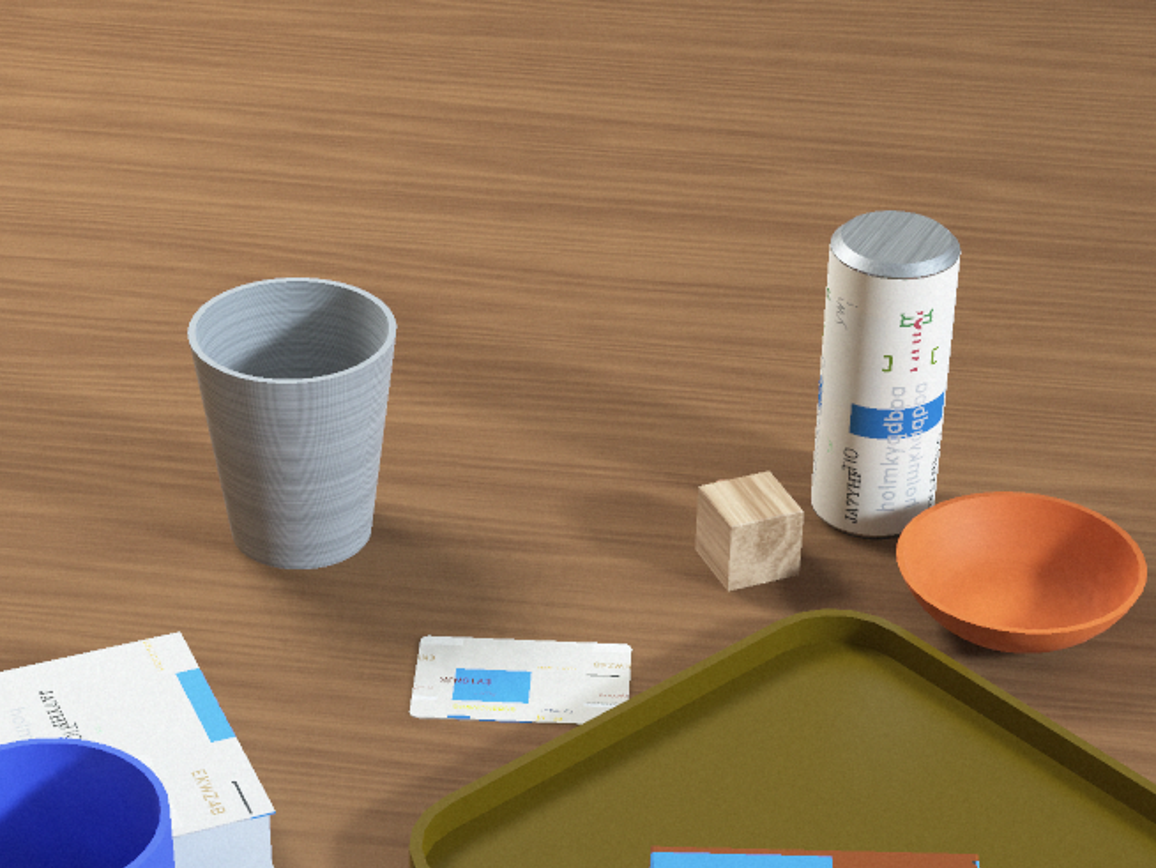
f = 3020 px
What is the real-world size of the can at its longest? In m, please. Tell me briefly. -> Maybe 0.14m.
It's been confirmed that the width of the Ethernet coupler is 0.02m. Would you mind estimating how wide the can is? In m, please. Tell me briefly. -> Around 0.05m, I'd say.
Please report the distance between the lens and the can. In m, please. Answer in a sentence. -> The can sits about 1.24m away.
